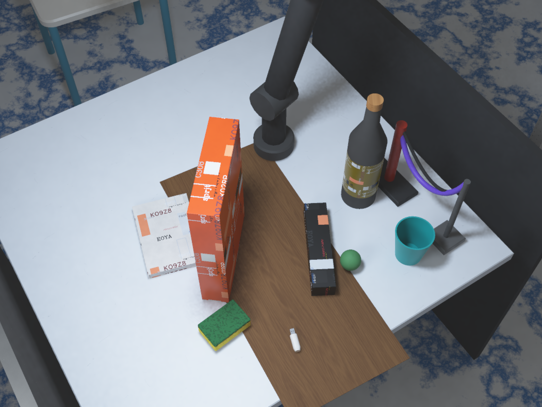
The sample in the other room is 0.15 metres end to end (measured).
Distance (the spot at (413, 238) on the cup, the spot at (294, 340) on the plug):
0.33 metres
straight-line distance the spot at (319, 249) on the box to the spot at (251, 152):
0.32 metres
